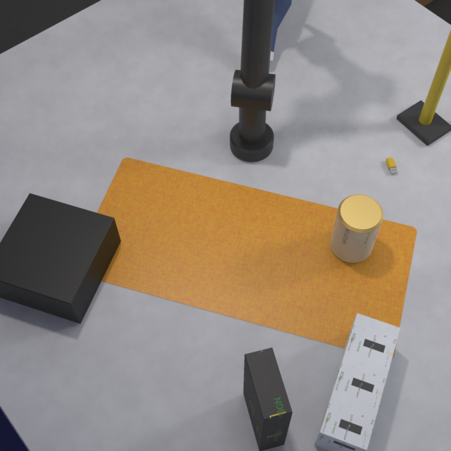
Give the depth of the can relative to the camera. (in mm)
1071 mm.
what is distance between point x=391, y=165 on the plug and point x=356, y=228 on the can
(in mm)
244 mm.
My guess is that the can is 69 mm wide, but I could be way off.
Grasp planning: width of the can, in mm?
71 mm.
